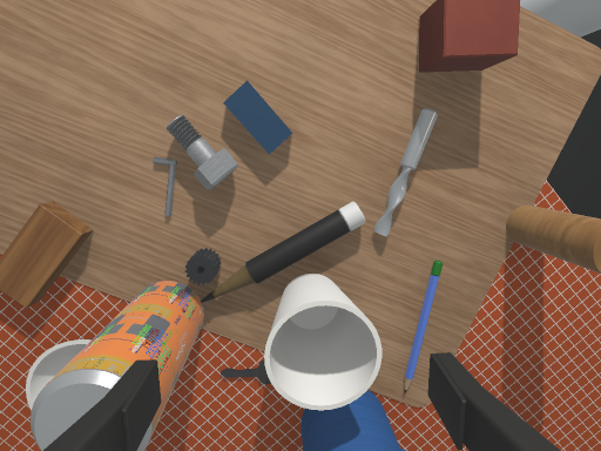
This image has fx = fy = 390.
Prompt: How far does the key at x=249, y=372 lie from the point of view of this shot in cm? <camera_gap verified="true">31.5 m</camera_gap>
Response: Roughly 31.5cm. The 31.5 m figure must have the wrong number or unit.

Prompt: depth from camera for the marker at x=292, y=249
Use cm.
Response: 28.2cm

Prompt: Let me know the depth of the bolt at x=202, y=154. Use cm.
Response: 26.6cm

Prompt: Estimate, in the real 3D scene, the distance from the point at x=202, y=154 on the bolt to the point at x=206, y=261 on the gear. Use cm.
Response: 7.4cm

